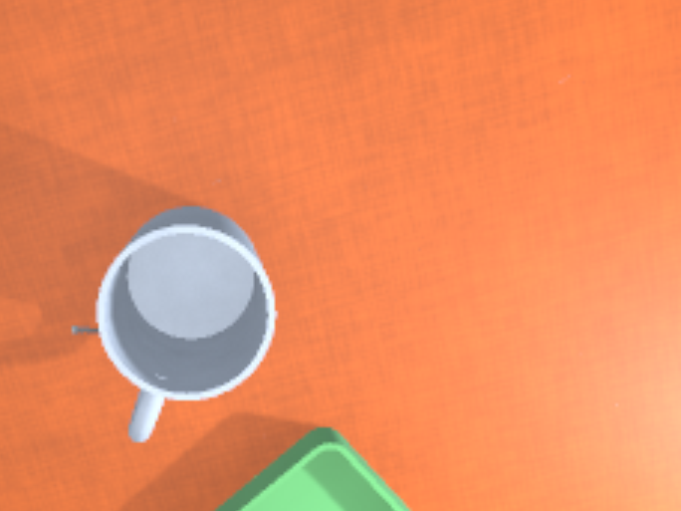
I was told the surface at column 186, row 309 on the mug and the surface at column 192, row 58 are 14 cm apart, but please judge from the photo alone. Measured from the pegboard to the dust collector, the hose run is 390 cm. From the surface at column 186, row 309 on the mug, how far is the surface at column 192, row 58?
12.3 cm

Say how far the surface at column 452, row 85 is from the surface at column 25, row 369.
26 cm

